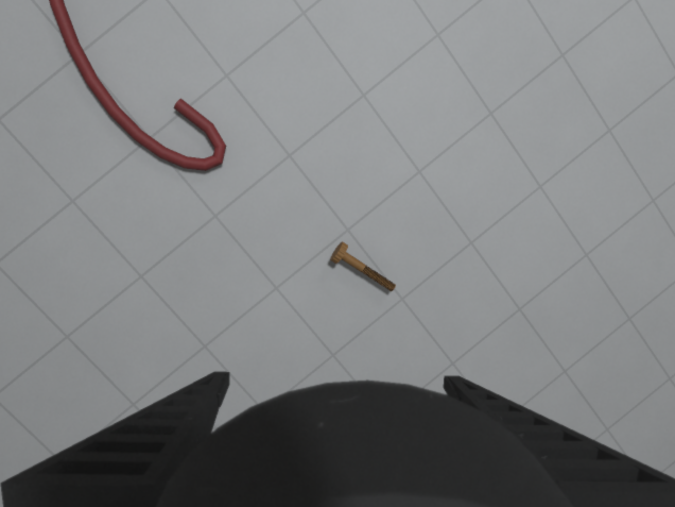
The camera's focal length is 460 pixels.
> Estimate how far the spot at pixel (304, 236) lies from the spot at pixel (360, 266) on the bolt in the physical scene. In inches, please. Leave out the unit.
1.4
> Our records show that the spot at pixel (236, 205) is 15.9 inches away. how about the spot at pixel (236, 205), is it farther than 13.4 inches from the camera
yes
